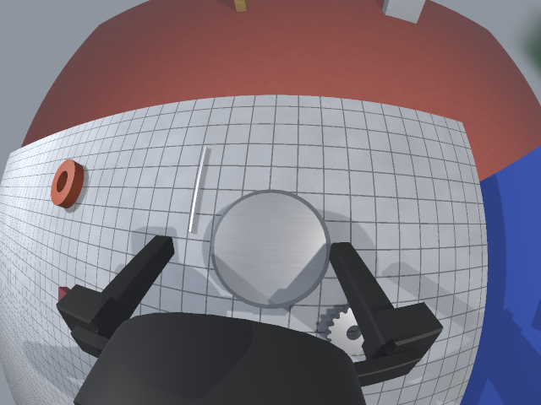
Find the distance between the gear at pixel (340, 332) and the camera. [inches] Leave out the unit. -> 5.5
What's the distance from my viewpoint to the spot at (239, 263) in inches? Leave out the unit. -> 5.5
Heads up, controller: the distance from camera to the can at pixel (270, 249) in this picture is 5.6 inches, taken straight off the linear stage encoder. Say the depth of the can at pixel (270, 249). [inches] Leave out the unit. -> 5.6
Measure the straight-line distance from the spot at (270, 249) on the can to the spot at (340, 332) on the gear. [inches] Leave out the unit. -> 3.5
